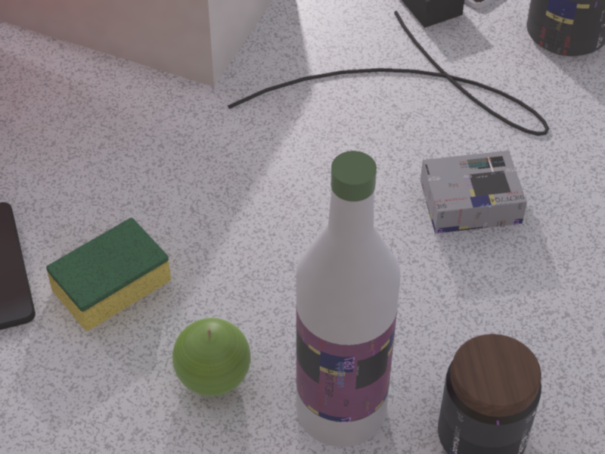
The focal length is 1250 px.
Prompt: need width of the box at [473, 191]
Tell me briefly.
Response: The box at [473, 191]: about 90 mm.

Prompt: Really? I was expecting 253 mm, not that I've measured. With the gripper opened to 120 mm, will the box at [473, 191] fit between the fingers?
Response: yes

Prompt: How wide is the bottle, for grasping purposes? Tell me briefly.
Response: Just about 73 mm.

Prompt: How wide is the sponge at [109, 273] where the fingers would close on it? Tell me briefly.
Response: Roughly 67 mm.

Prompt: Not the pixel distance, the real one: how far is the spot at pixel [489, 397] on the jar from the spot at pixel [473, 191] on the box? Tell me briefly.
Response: About 273 mm.

